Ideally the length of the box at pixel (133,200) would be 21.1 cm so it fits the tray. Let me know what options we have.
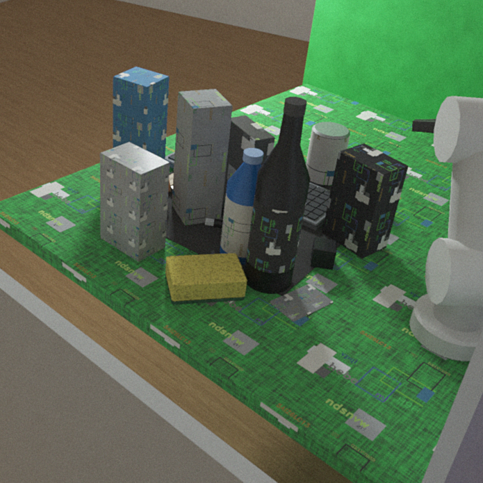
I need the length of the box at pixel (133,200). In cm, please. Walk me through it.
Depth ≈ 107.8 cm
Opposite edges: (134, 145), (134, 259)
Apparent size = 259 - 145 = 114 px
Focal length ≈ 680 px
True size = depth × apparent size / focal length = 107.8 × 114 / 680 = 18.1 cm
